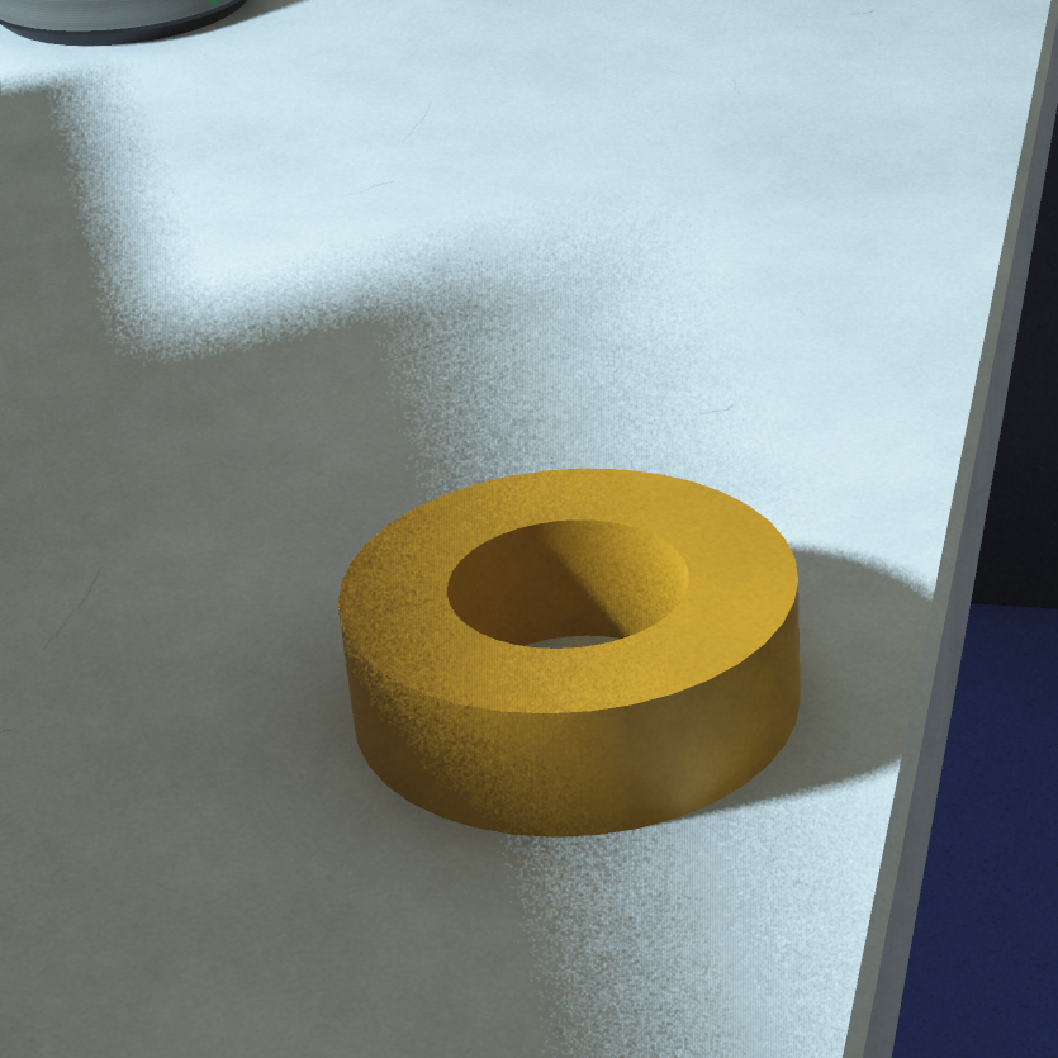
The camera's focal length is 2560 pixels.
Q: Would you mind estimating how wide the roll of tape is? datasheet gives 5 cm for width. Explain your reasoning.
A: Real size = 5.0 cm, as given
Answer: 5.0 cm
